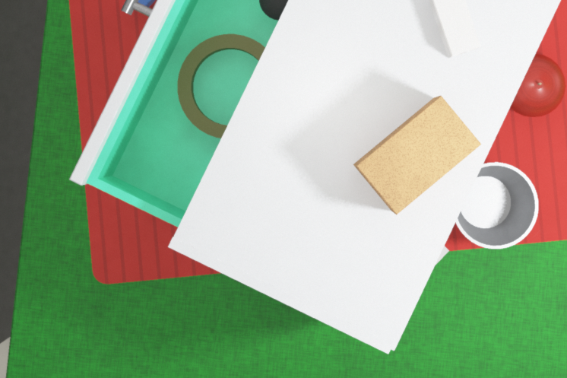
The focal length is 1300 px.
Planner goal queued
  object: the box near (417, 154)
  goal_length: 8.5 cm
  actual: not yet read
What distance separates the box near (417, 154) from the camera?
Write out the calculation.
Physical size ≈ 9.4 cm
Opposite edges: (374, 189), (460, 118)
Apparent size = sqrt((460 - 374)^2 + (189 - 118)^2) = 112 px
Distance from the camera = focal length * physical size / apparent size = 1300 * 9.4 / 112 = 109.1 cm
